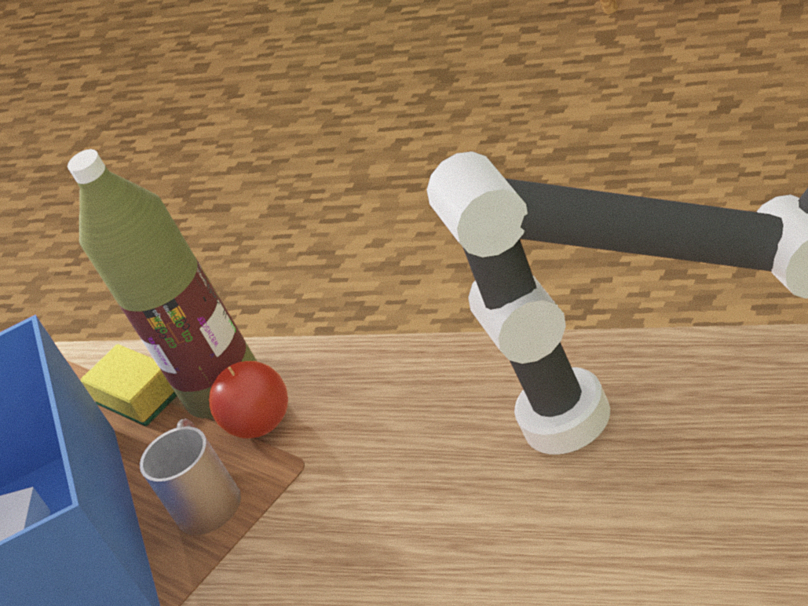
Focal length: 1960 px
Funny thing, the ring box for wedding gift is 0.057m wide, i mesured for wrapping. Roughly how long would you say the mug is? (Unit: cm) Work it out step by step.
Distance from the camera ≈ 186.6 cm
Edge pixels: (160, 436), (221, 525)
Size in pixels = sqrt((221 - 160)^2 + (525 - 436)^2) = 108 px
Actual size = distance from the camera * size in pixels / focal length = 186.6 * 108 / 1960 = 10.3 cm
